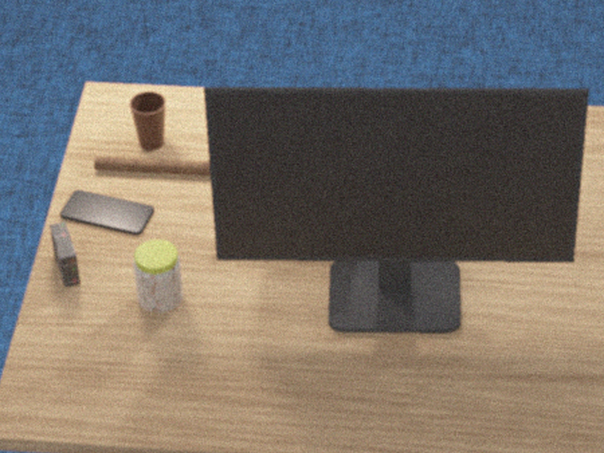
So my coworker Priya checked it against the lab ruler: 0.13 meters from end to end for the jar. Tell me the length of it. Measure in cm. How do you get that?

Real span = 13.0 cm (as stated)
There's nothing to calculate: the length is 13.0 cm.
